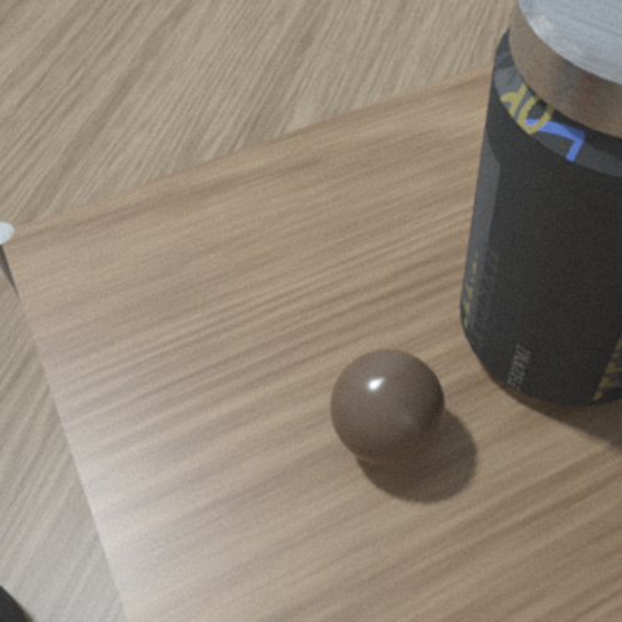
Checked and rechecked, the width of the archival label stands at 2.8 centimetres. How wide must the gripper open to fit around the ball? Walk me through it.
Distance ~ 20.1 cm
Opposite edges: (331, 406), (445, 406)
Size in pixels = 445 - 331 = 114 px
Focal length ~ 820 px
Actual size = distance * size in pixels / focal length = 20.1 * 114 / 820 = 2.8 cm
